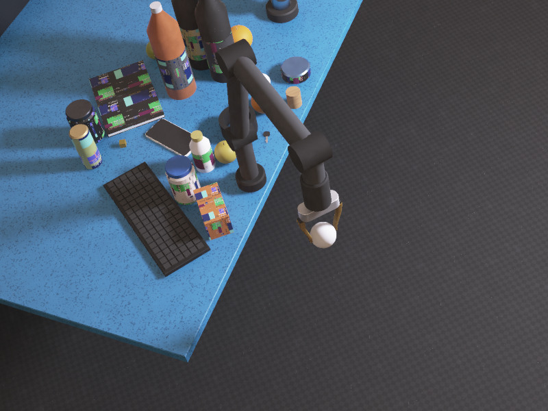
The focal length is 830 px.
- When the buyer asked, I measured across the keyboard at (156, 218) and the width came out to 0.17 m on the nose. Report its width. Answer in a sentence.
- The span of the keyboard at (156, 218) from edge to edge is 0.17 m.
